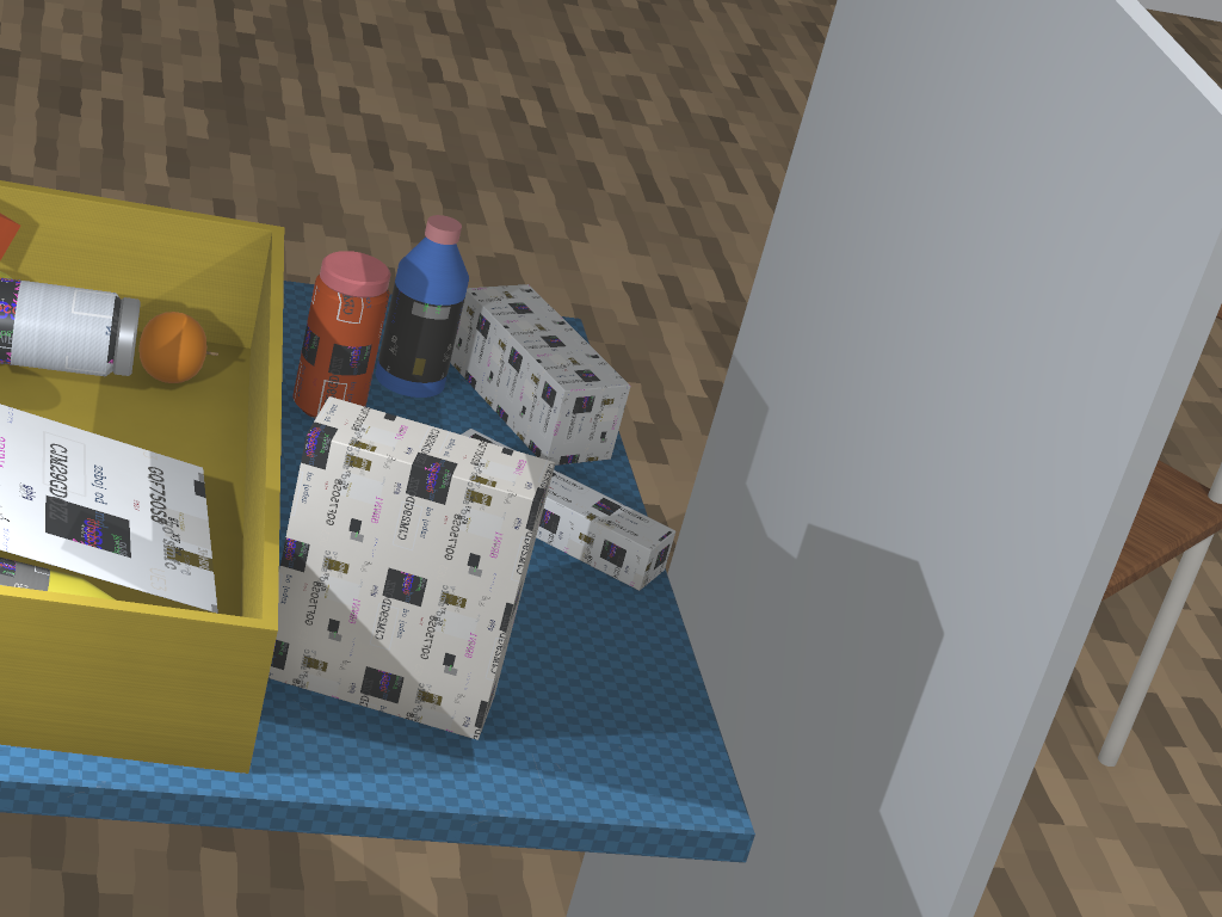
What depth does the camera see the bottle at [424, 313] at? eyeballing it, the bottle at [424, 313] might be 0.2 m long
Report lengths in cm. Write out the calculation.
Physical size ≈ 16.5 cm
Endpoints: (406, 395), (446, 216)
Apparent size = √((446 - 406)² + (395 - 216)²) = 183 px
Focal length ≈ 2430 px
Depth = focal length × physical size / apparent size = 2430 × 16.5 / 183 = 219.1 cm
